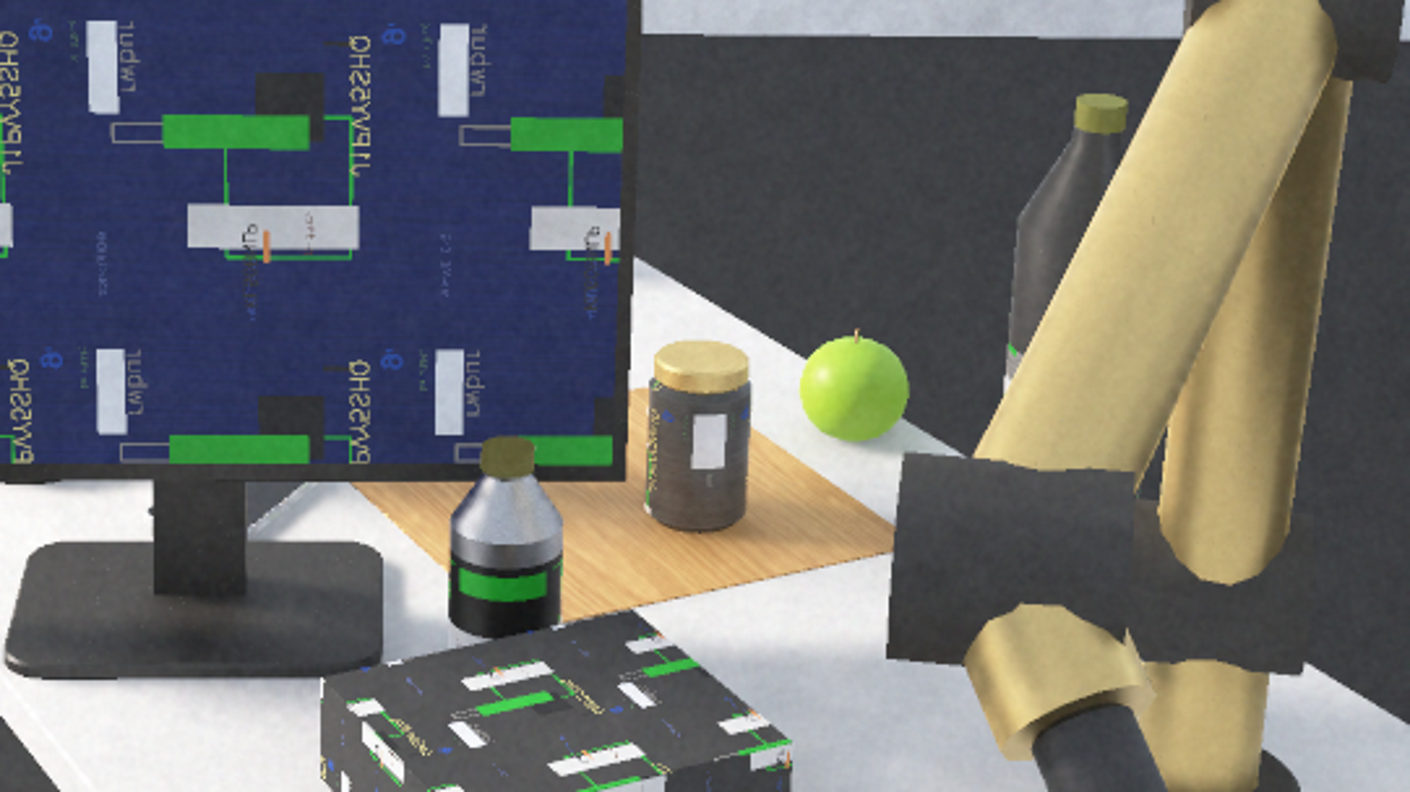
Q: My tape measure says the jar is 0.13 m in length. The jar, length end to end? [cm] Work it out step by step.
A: Physical size = 13.0 cm, as given
There's nothing to calculate: the length is 13.0 cm.
